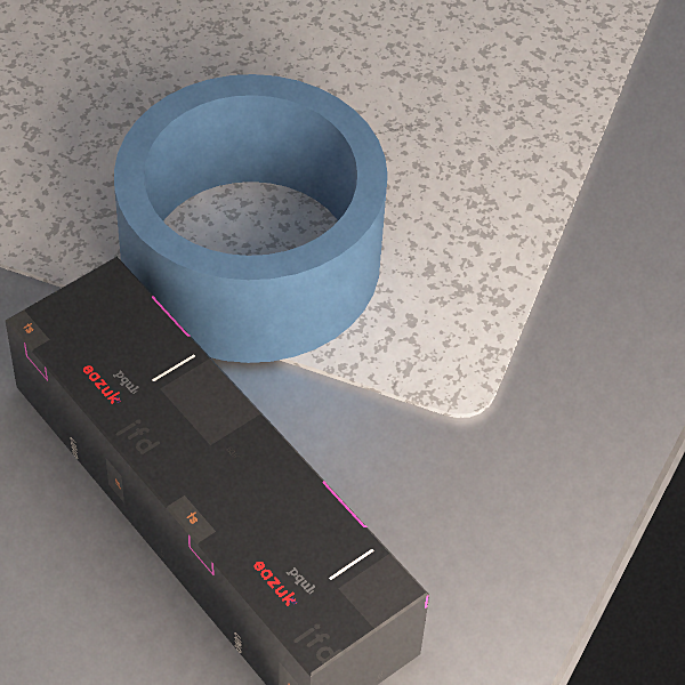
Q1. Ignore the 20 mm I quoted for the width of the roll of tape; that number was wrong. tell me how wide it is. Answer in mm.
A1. I'd say 93 mm.

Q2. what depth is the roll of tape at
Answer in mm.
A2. Maybe 726 mm.

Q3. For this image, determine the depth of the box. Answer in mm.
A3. Roughly 612 mm.

